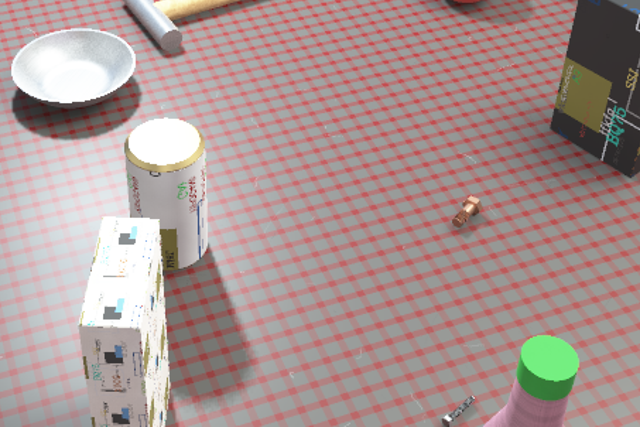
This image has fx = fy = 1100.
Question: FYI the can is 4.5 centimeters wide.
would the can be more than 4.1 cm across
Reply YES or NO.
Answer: YES

